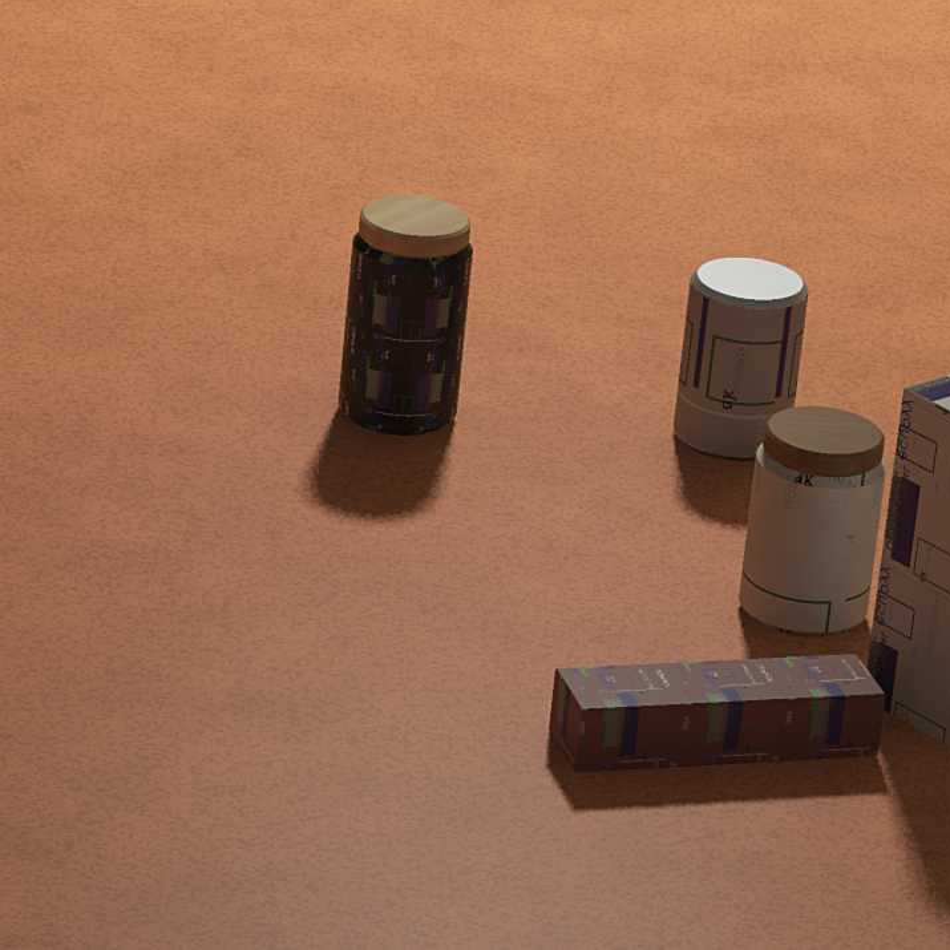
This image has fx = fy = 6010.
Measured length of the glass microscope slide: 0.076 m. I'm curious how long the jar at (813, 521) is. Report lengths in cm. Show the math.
Distance: about 353.2 cm
Endpoints: (799, 636), (827, 408)
Span in the image = sqrt((827 - 799)^2 + (636 - 408)^2) = 230 px
True span = distance * span in the image / focal length = 353.2 * 230 / 6010 = 13.5 cm
